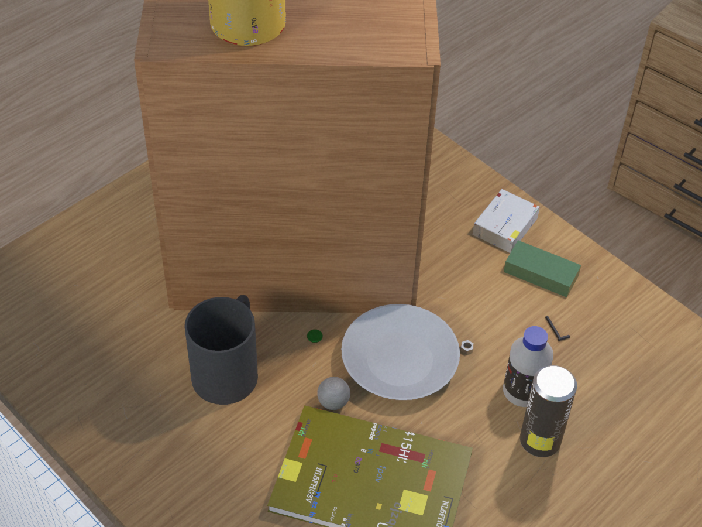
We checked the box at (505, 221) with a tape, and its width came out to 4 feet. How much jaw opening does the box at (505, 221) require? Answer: I think there's been a mix-up: it looks like 0.2 feet, not 4 feet.
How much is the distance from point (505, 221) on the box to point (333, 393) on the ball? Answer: 1.3 feet
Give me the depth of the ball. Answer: 5.2 feet
